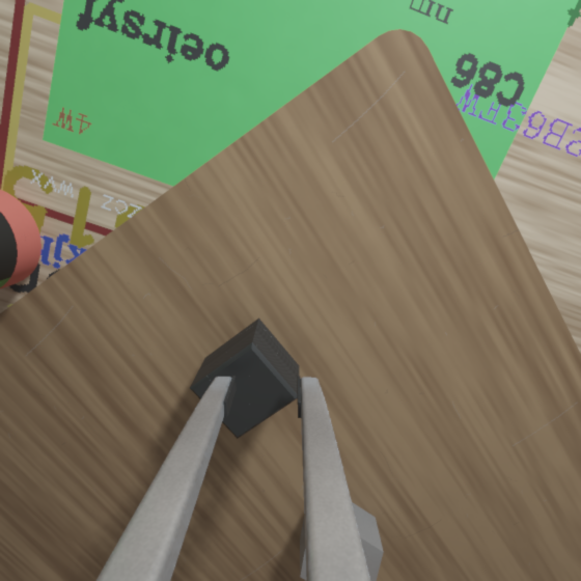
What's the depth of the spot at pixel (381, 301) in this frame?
Roughly 6.8 in
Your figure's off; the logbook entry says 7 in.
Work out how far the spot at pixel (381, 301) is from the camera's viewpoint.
7 in
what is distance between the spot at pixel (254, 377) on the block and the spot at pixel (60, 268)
Roughly 4.1 in
